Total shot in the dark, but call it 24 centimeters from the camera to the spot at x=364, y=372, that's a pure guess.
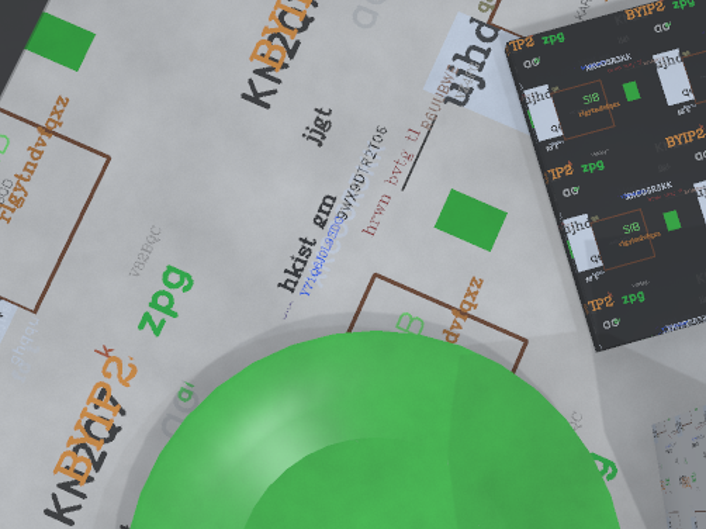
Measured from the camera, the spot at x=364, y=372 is 75 centimeters away.
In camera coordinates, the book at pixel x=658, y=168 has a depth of 77 centimeters.
